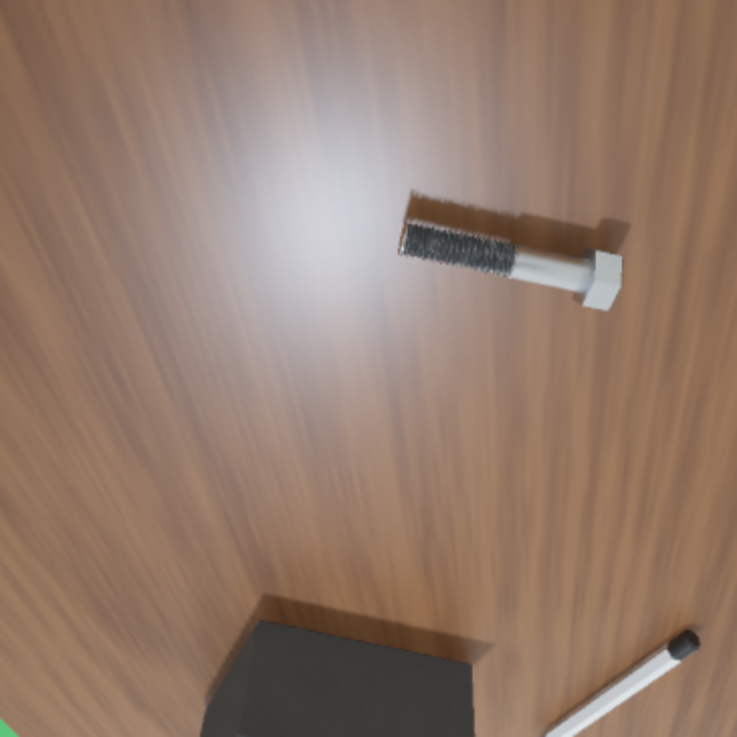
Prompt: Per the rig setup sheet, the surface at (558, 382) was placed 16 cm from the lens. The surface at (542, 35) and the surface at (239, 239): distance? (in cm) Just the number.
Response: 6.3

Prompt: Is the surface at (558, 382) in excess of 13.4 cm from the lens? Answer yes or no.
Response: yes

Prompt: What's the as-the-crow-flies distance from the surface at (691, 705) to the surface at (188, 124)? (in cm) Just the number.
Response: 25

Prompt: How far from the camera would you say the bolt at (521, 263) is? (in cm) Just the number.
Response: 13

